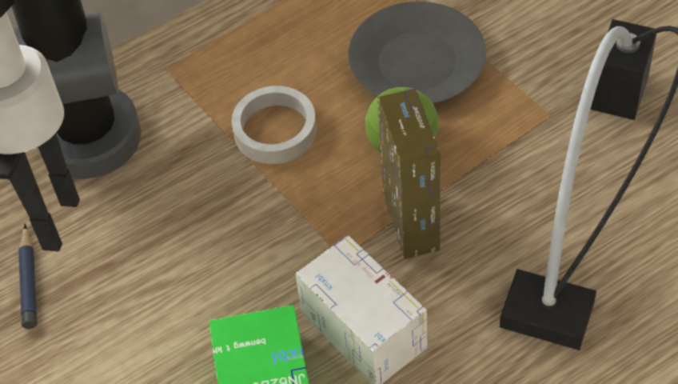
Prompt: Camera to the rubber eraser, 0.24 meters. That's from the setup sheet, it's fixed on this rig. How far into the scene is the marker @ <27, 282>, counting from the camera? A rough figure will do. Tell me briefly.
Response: Maybe 1.4 meters.

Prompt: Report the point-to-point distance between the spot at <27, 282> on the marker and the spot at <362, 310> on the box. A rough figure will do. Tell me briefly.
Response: 0.4 meters or so.

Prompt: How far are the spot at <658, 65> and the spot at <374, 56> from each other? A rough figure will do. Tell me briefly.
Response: ~0.3 meters

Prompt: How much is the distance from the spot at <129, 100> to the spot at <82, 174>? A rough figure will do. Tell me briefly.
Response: Roughly 0.1 meters.

